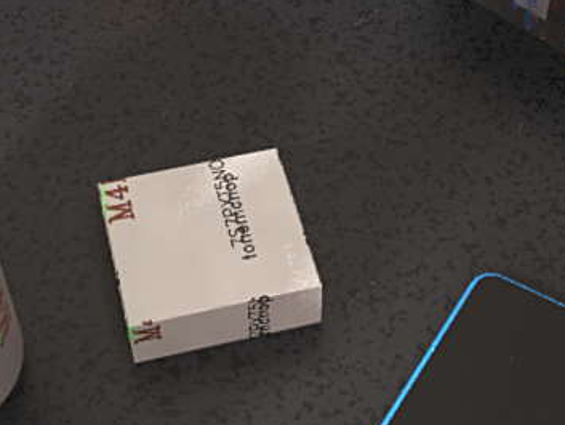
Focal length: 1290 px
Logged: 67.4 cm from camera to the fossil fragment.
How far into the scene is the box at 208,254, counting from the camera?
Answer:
Approximately 53 cm.
